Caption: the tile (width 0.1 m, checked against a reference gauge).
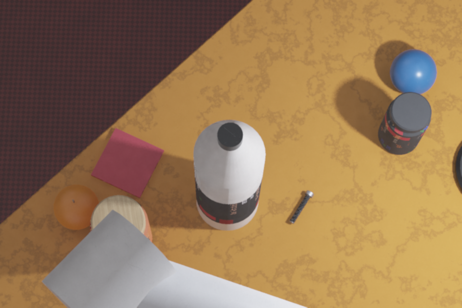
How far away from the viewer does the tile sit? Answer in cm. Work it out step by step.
True span = 10.0 cm, as given
Endpoints: (103, 150), (151, 174)
Span in pixels = √((151 - 103)² + (174 - 150)²) = 54 px
Focal length ≈ 1130 px
Distance = focal length · true span / span in pixels = 1130 · 10.0 / 54 = 209.3 cm
